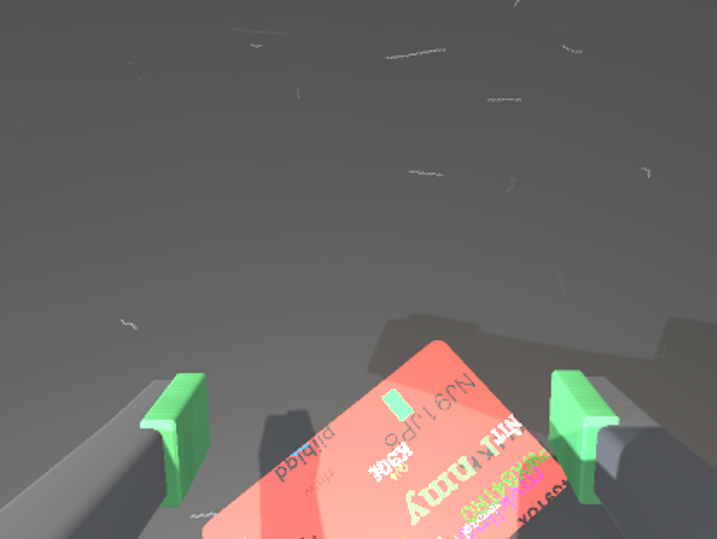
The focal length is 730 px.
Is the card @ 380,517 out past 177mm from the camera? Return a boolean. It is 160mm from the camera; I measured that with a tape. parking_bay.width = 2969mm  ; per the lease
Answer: false
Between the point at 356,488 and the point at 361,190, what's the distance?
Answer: about 81mm
